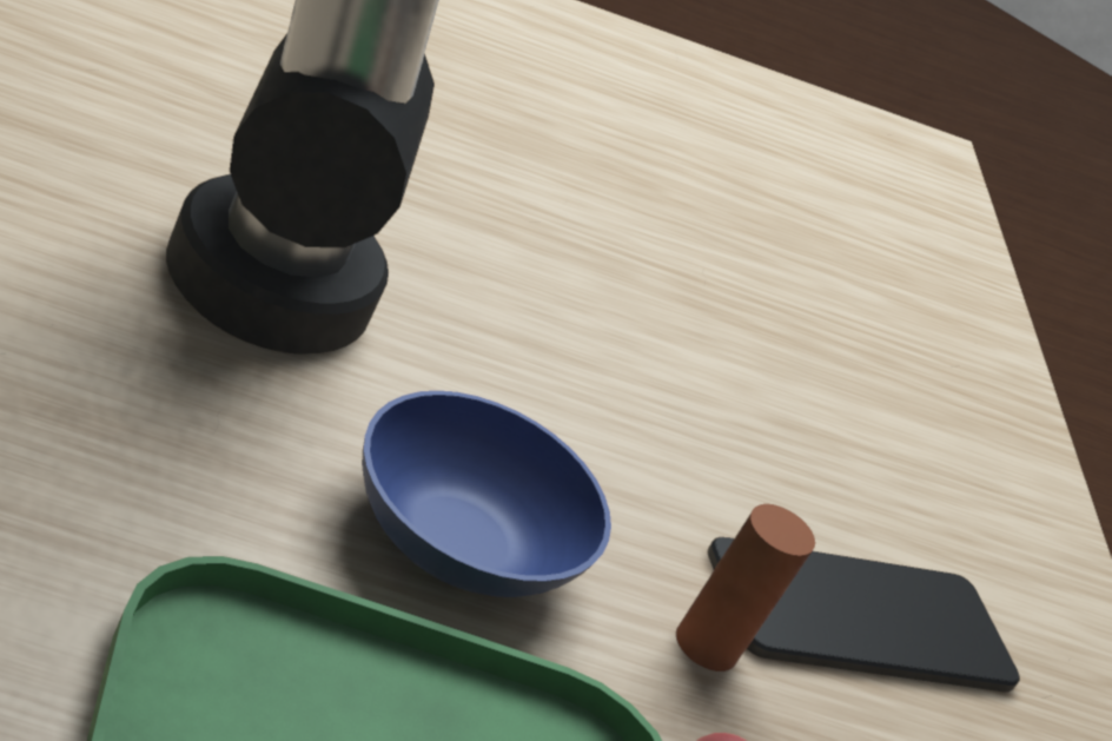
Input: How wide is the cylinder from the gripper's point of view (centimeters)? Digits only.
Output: 3.2
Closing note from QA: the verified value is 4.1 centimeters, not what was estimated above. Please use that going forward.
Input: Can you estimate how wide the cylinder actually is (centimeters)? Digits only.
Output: 4.1
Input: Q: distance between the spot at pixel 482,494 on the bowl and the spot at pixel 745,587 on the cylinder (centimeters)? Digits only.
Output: 17.8
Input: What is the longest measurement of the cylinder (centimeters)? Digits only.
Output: 11.2
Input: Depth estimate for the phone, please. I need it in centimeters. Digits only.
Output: 138.1
